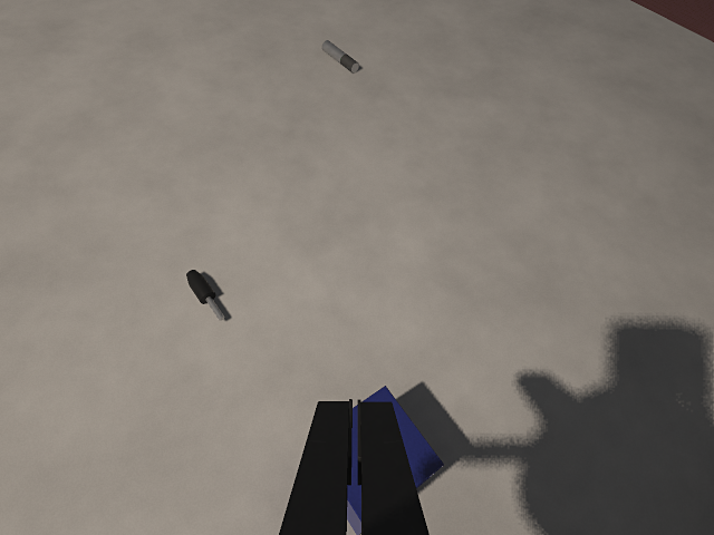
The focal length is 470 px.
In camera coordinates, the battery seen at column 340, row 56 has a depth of 44.4 cm.
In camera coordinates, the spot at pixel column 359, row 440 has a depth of 8.5 cm.
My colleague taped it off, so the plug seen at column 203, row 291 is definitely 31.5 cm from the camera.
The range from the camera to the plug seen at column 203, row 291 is 31.5 cm.
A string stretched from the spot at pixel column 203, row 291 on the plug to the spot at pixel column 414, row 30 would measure 39.4 cm.
